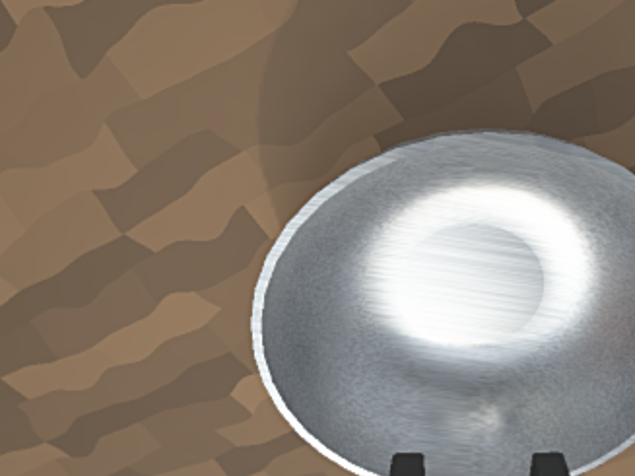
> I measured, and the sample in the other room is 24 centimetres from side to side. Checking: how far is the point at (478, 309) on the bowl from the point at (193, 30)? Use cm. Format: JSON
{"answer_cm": 14.1}
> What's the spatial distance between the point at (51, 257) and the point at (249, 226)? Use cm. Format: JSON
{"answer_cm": 8}
